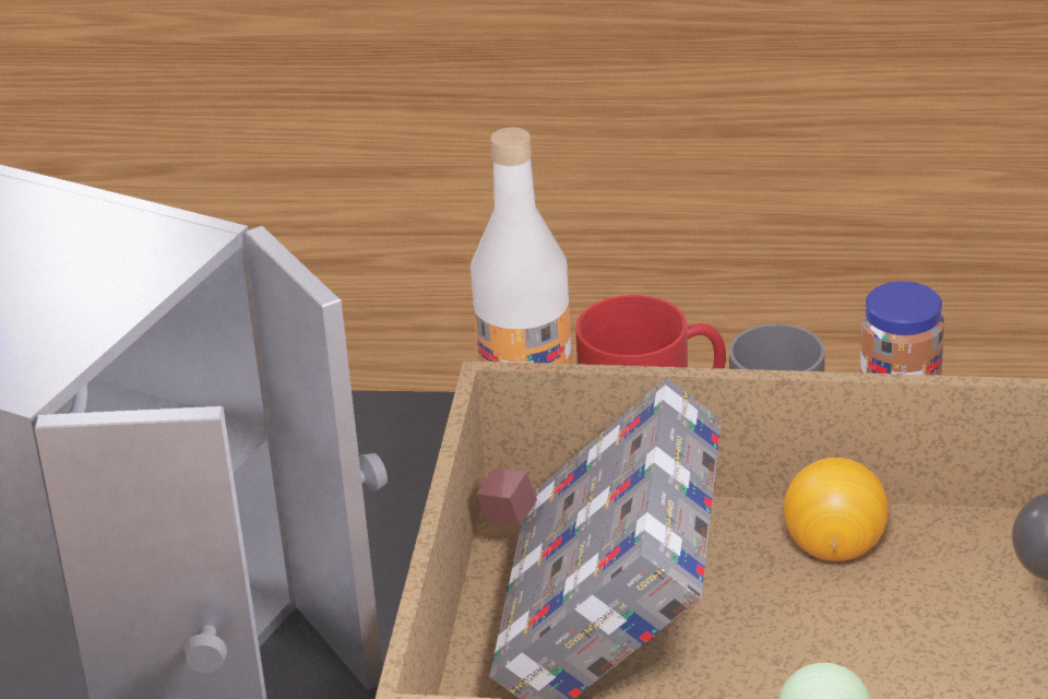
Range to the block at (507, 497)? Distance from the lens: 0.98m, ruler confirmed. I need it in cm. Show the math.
Distance from the camera ~ 98.0 cm (your figure)
There's nothing to calculate: the depth is 98.0 cm.
